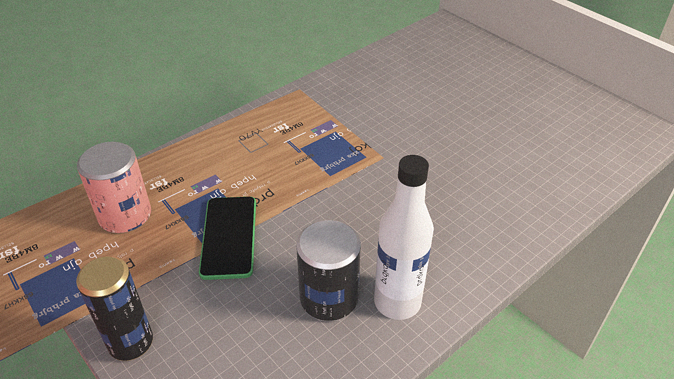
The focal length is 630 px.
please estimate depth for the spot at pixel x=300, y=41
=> ~2.536 meters
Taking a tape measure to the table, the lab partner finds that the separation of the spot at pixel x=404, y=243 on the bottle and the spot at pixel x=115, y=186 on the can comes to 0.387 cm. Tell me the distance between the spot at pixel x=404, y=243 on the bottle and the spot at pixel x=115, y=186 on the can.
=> That 0.387 cm doesn't fit this picture. I'd estimate 0.387 meters.
